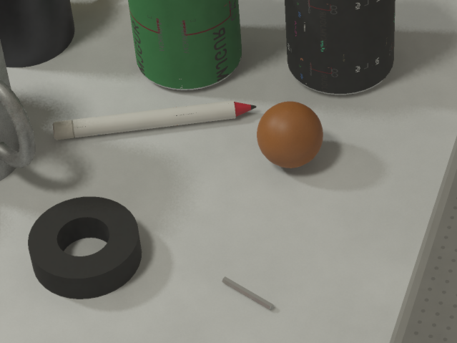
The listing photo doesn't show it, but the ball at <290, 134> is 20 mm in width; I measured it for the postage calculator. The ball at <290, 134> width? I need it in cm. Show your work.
Actual span = 2.0 cm, as given
No estimate is needed, so the answer is 2.0 cm.
